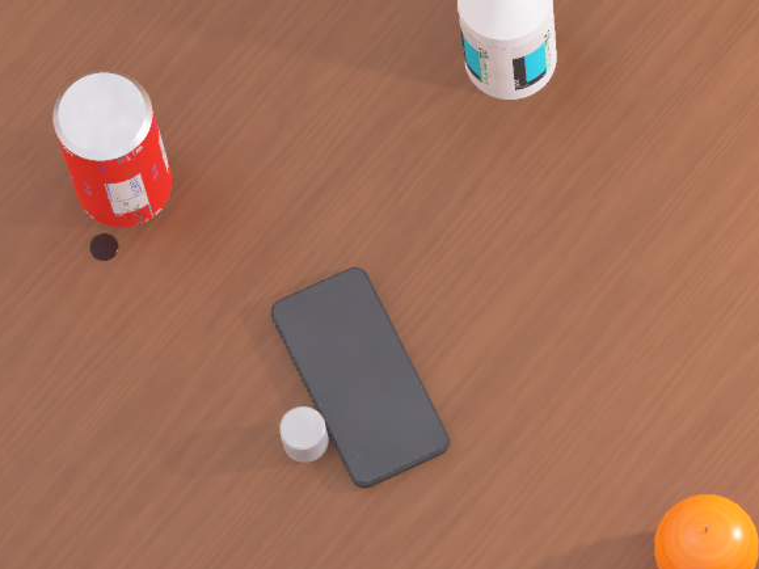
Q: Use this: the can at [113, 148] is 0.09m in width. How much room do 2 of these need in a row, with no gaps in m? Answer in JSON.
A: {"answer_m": 0.18}
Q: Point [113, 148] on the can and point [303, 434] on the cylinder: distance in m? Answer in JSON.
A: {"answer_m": 0.32}
